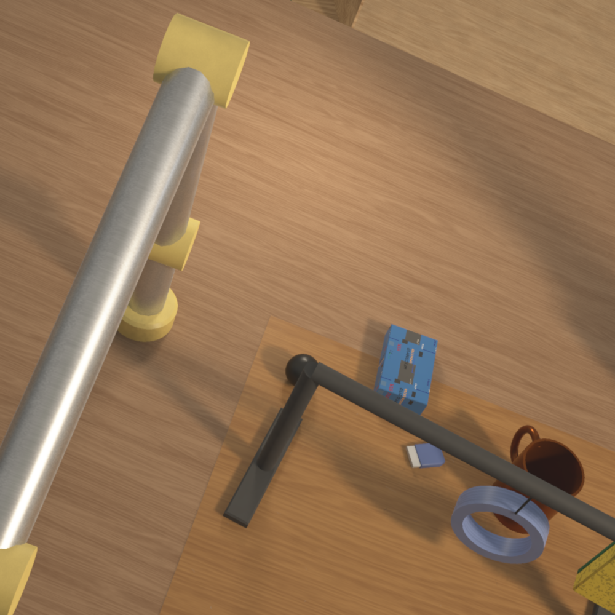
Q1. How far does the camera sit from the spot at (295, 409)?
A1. 1103 mm.

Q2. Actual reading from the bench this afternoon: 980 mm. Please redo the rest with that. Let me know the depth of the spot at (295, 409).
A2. 980 mm.

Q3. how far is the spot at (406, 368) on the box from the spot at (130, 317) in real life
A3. 313 mm.

